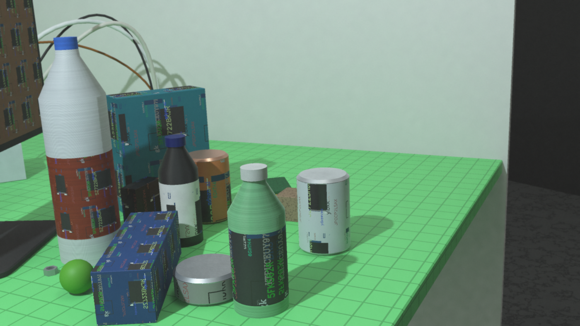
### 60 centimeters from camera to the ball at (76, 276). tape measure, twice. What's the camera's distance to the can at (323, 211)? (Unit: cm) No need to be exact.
approximately 67 centimeters

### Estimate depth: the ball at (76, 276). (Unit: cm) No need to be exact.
60 centimeters

